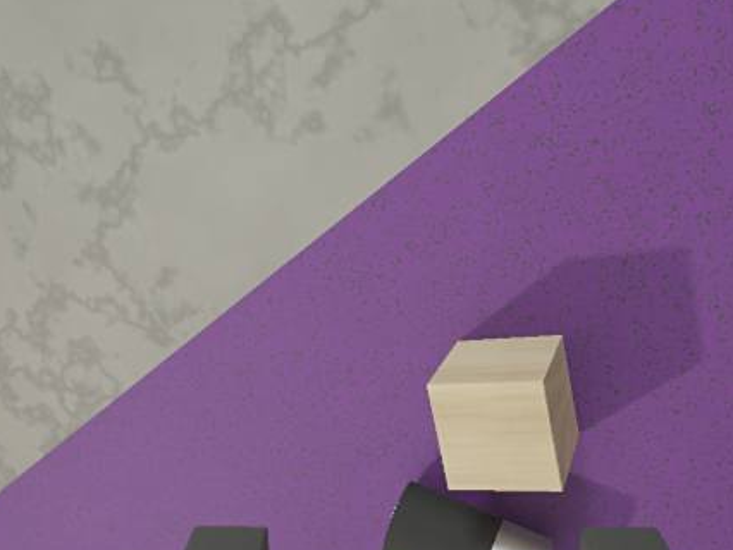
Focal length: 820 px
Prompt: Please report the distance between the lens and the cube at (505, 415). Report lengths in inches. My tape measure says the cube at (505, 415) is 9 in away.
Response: 9 in.

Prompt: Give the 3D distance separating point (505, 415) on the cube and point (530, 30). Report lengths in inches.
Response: About 4.2 in.

